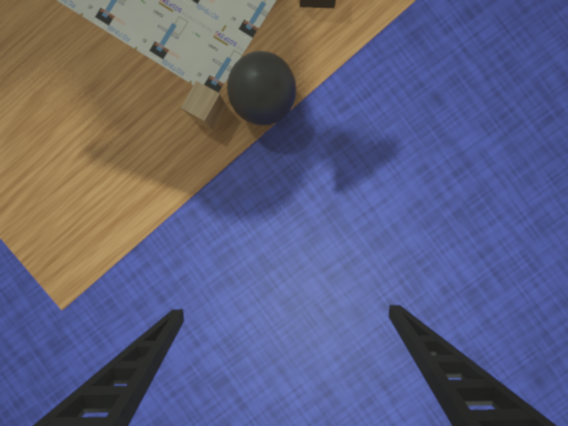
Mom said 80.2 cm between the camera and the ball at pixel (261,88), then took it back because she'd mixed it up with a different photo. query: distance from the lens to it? 22.5 cm
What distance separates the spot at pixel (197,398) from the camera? 28.3 cm
